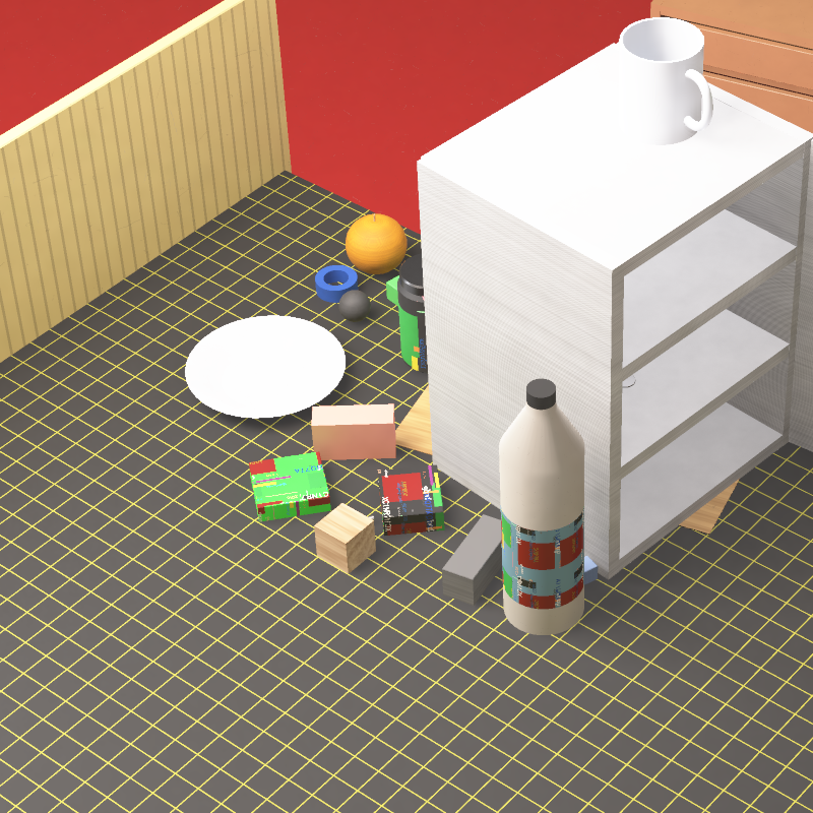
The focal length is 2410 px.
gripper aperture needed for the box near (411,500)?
0.07 m

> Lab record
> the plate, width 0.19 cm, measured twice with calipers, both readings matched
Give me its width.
0.19 cm can't be right. It looks like about 0.19 m.

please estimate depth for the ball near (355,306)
2.98 m

